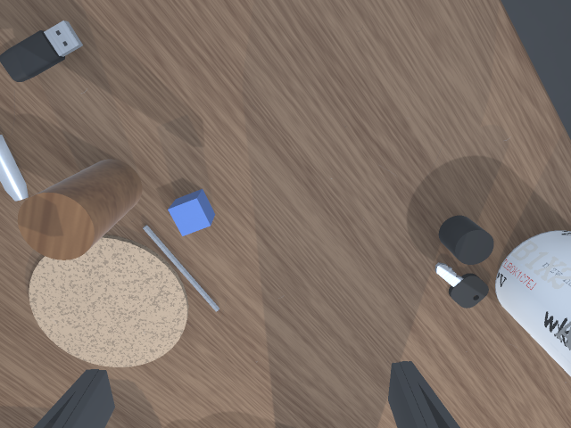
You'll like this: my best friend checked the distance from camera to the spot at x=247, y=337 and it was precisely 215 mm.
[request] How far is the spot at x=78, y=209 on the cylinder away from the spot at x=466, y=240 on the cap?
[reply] 165 mm
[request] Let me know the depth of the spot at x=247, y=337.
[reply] 215 mm
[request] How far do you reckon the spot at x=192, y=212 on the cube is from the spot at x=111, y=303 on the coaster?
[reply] 77 mm
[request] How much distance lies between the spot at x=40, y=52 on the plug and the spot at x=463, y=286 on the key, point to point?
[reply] 231 mm
